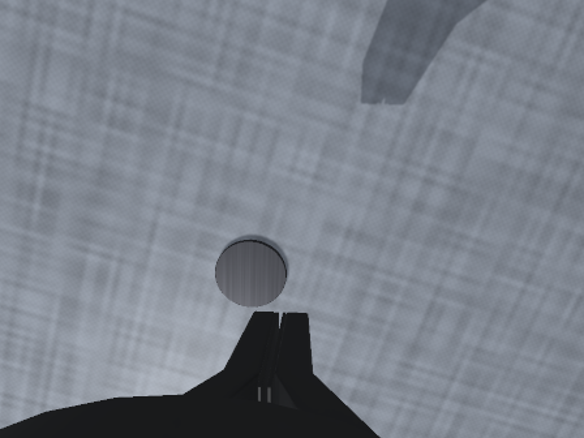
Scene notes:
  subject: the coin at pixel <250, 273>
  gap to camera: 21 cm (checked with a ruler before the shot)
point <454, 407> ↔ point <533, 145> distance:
13.2 cm
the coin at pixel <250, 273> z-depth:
21 cm
